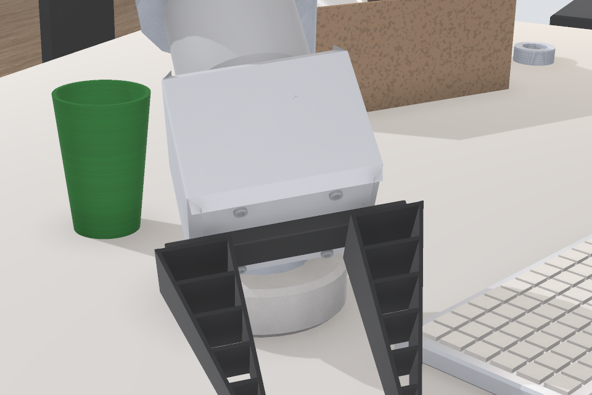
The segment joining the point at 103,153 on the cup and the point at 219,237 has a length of 49 centimetres.
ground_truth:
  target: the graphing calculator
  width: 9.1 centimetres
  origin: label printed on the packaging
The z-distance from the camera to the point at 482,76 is 133 centimetres.
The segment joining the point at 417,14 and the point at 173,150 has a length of 87 centimetres.
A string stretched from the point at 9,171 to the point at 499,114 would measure 53 centimetres.
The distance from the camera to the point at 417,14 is 125 centimetres.
